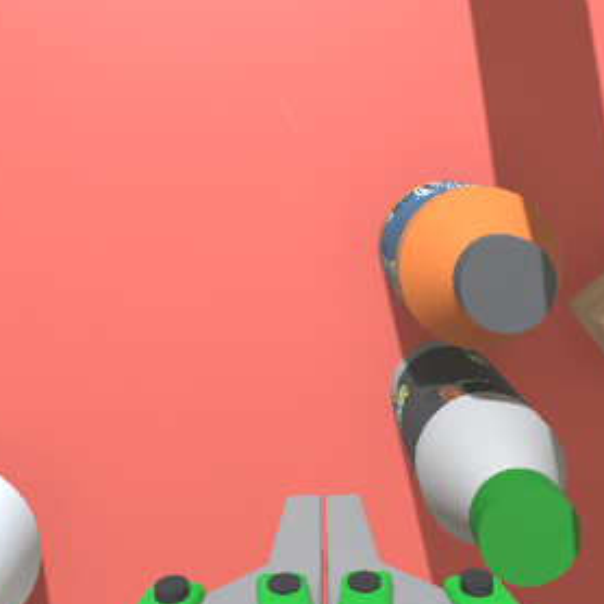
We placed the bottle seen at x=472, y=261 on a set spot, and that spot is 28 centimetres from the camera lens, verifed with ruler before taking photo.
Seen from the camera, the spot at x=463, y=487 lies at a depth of 30 centimetres.
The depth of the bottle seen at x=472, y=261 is 28 centimetres.
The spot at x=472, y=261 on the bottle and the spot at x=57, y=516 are 29 centimetres apart.
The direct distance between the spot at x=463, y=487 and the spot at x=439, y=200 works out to 11 centimetres.
